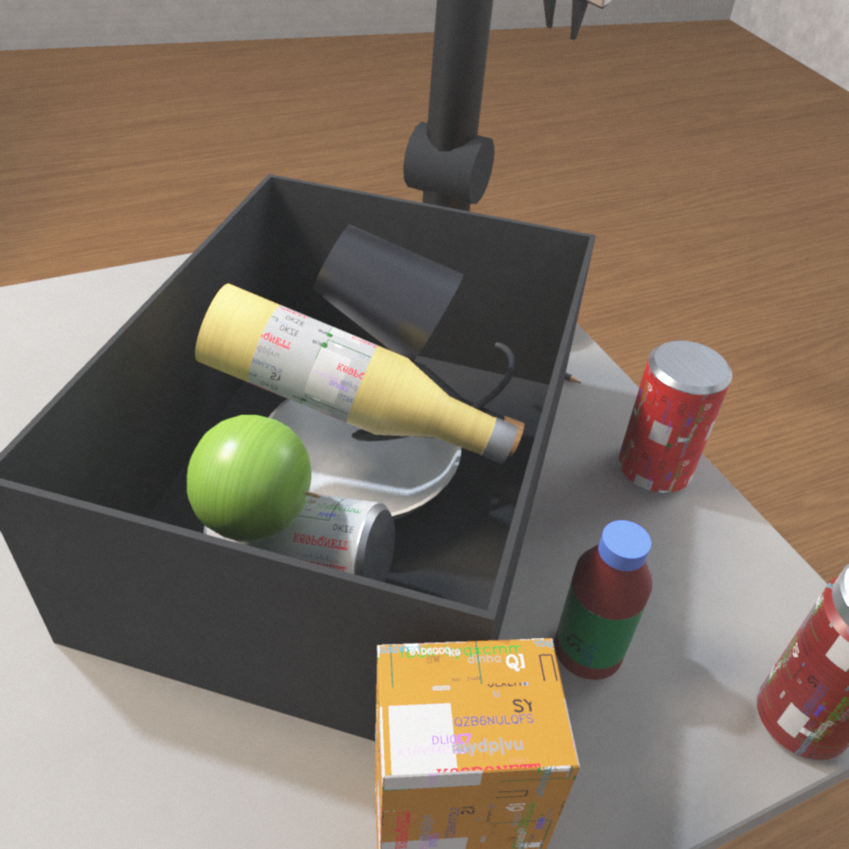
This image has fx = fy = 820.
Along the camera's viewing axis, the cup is 603 millimeters out.
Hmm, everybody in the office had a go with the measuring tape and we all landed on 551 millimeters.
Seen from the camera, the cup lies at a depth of 551 millimeters.
